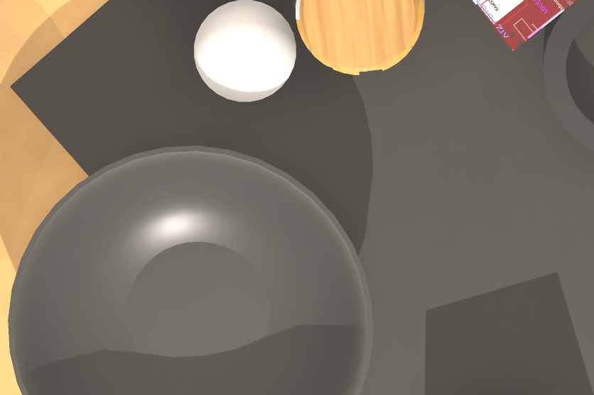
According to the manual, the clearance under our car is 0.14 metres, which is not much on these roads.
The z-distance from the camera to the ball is 2.23 metres.
